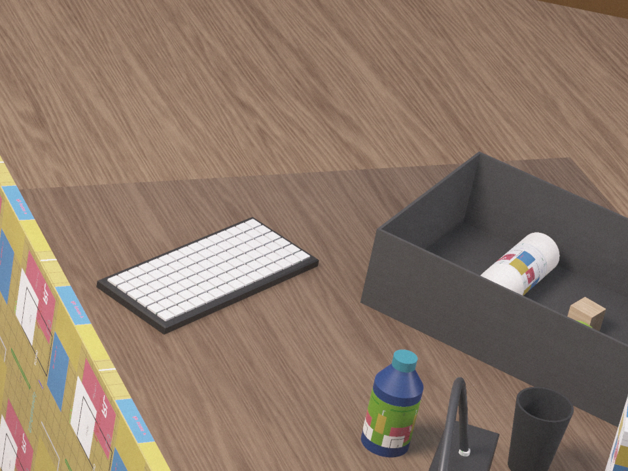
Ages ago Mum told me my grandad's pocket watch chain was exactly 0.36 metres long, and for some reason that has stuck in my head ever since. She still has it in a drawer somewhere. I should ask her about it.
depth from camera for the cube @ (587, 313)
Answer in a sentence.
It's roughly 3.3 metres from the lens.

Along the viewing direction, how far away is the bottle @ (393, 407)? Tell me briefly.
About 2.97 metres from the camera.

